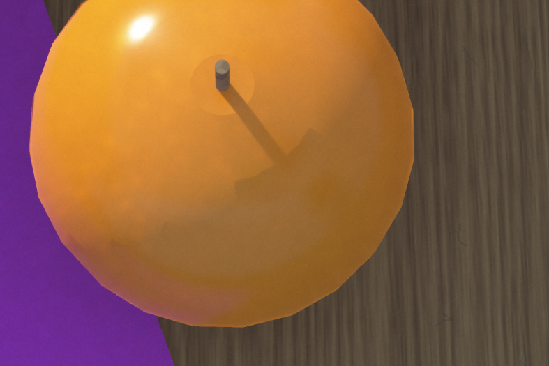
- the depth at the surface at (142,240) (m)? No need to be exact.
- 0.2 m
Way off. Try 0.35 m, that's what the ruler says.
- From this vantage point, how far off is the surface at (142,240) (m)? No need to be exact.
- 0.35 m
